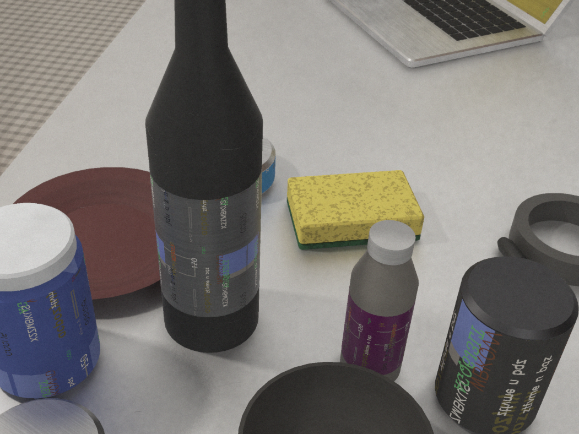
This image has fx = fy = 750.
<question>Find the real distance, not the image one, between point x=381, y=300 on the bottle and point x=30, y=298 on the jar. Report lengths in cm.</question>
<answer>Roughly 22.6 centimeters.</answer>
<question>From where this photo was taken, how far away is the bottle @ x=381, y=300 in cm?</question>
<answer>Roughly 49.7 centimeters.</answer>
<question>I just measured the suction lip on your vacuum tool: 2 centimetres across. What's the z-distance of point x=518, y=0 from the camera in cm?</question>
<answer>Roughly 103.9 centimeters.</answer>
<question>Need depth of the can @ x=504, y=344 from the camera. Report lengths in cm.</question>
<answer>Roughly 46.6 centimeters.</answer>
